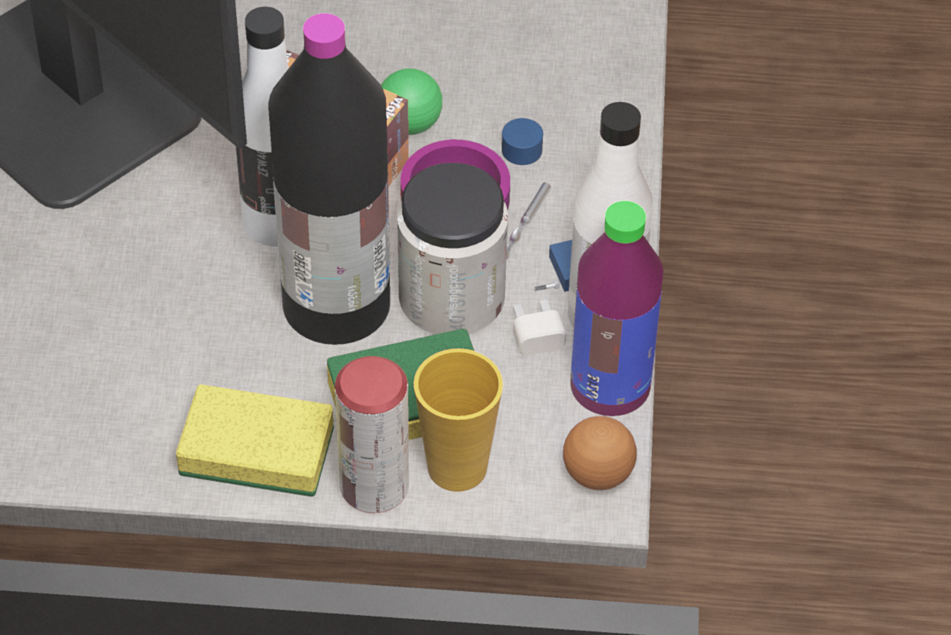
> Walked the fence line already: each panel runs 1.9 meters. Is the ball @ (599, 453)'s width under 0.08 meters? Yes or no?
Yes
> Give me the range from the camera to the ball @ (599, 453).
1.92 meters
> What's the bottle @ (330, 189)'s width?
0.09 meters
